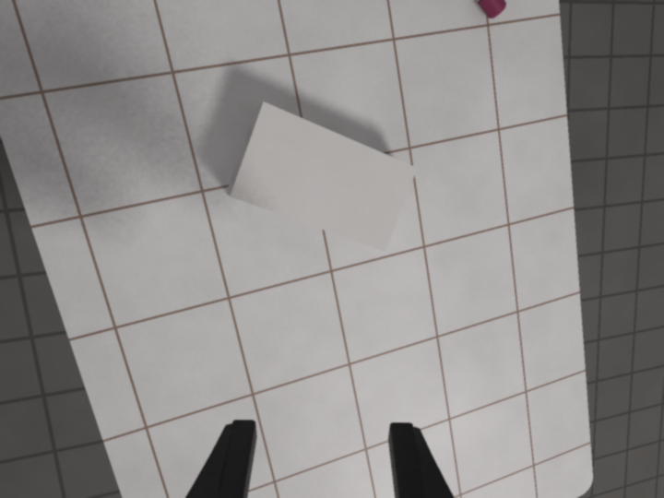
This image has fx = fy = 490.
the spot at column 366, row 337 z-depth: 0.222 m
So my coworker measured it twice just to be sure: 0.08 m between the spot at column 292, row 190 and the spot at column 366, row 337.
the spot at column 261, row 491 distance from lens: 0.22 m
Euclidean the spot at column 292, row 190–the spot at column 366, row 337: 0.08 m
